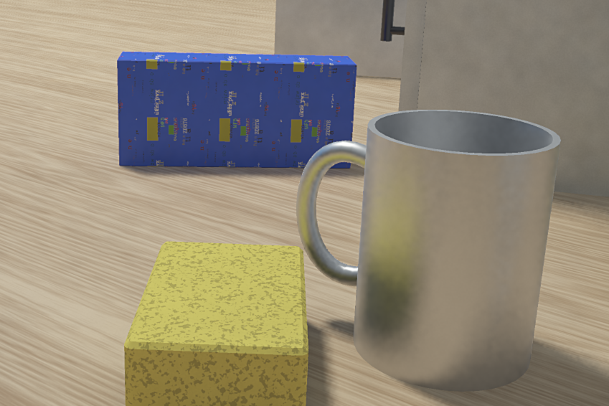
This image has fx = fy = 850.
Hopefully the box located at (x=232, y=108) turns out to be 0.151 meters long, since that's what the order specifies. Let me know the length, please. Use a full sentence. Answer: Along its longest axis, the box located at (x=232, y=108) measures 0.181 meters.
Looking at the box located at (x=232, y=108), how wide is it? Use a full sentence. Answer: The box located at (x=232, y=108) has a width of 0.087 meters.
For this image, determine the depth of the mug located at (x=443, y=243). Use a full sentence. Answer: The distance from the camera to the mug located at (x=443, y=243) is 0.341 meters.
